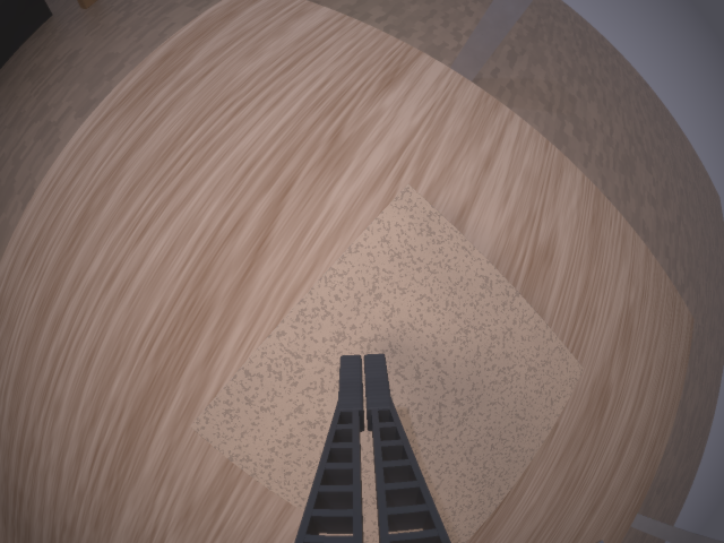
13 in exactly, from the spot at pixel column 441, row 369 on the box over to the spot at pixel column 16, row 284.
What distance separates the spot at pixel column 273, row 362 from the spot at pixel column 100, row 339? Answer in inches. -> 6.1 in
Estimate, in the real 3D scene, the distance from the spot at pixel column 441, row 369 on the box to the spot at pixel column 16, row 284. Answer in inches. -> 13 in
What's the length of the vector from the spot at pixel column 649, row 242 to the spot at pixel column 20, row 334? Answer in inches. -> 82.2 in
